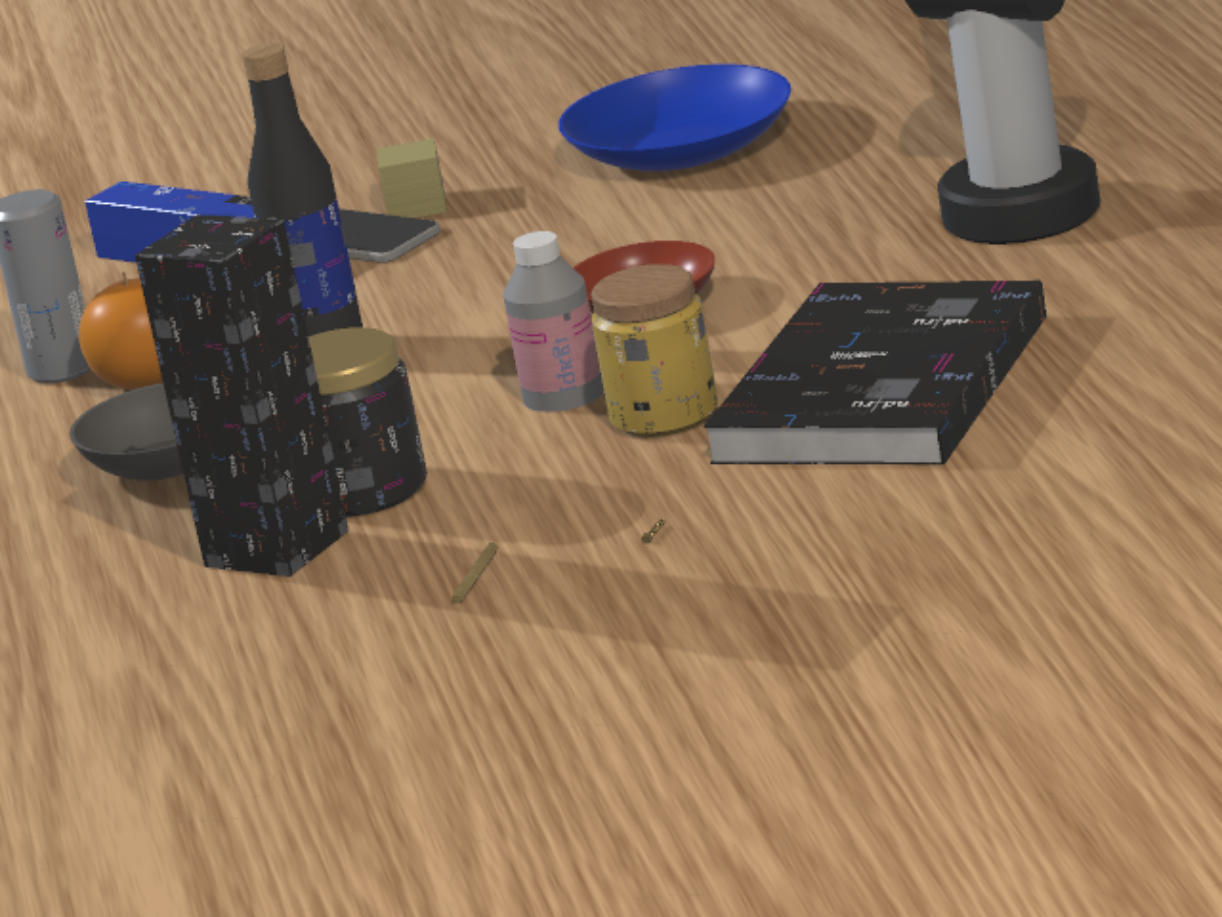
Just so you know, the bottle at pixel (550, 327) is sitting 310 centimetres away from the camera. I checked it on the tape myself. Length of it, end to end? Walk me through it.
Depth = 310.0 cm (your figure)
Endpoints: (533, 234), (566, 409)
Span in the image = √((566 − 533)² + (409 − 234)²) = 178 px
Focal length ≈ 4520 px
Actual span = depth × span in the image ÷ focal length = 310.0 × 178 ÷ 4520 = 12.2 cm
